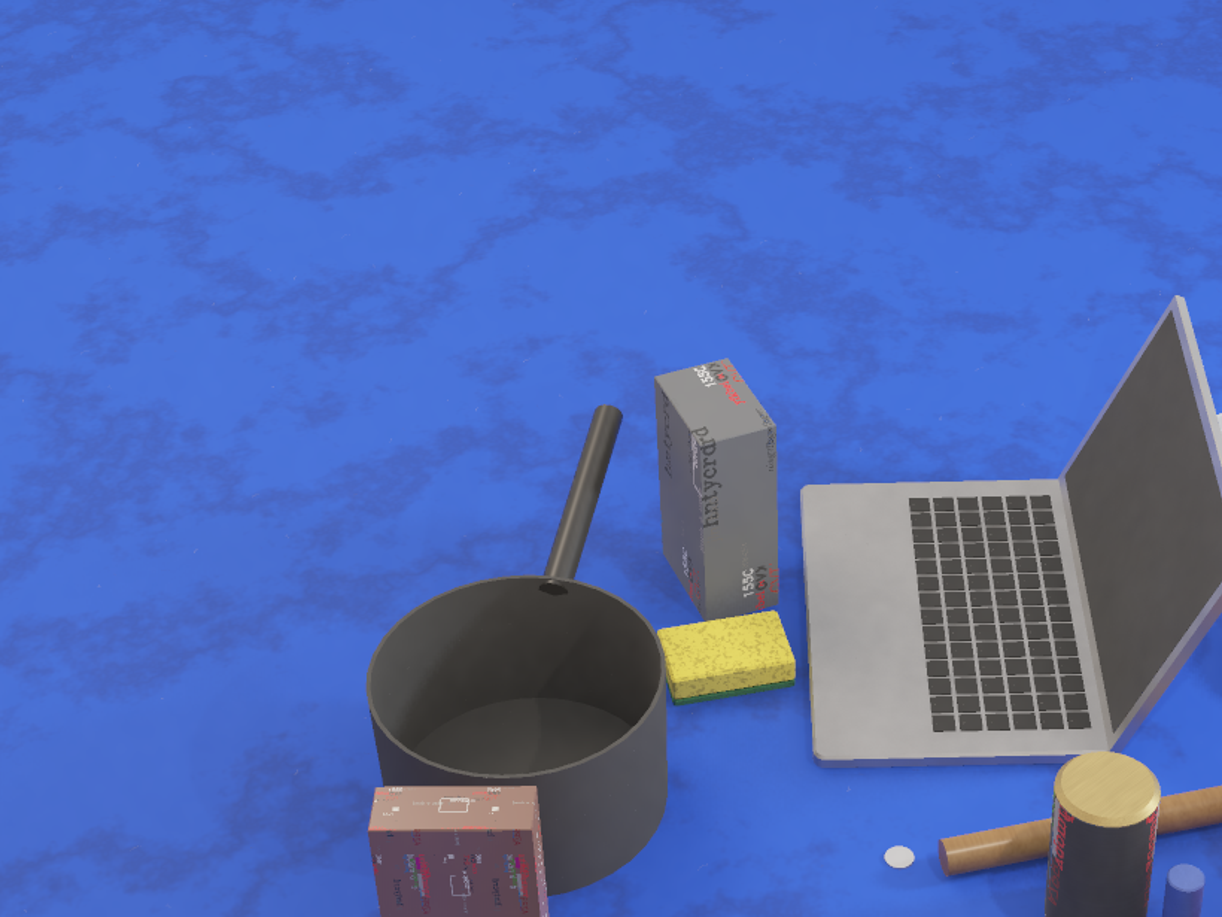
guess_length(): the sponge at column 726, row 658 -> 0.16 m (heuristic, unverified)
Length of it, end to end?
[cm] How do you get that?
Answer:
Distance ≈ 181.0 cm
Endpoints: (666, 668), (788, 647)
Size in the image = sqrt((788 - 666)^2 + (668 - 647)^2) = 124 px
Focal length ≈ 2510 px
True size = distance * size in the image / focal length = 181.0 * 124 / 2510 = 8.9 cm
